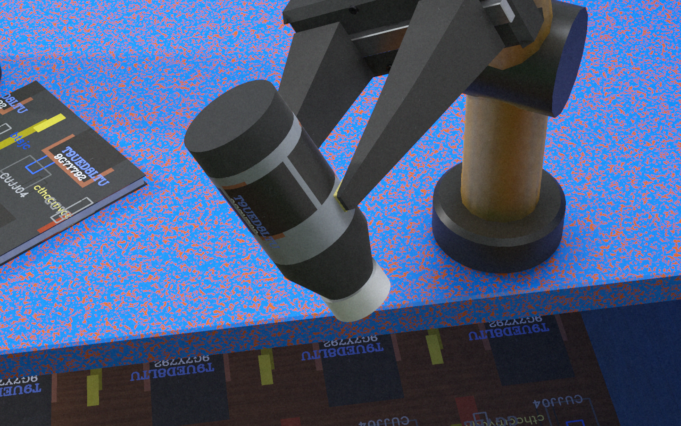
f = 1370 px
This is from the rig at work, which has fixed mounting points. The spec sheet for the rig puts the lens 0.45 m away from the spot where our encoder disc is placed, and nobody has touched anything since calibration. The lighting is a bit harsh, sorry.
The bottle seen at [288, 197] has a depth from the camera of 0.57 m.
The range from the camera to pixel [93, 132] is 1.076 m.
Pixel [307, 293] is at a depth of 0.961 m.
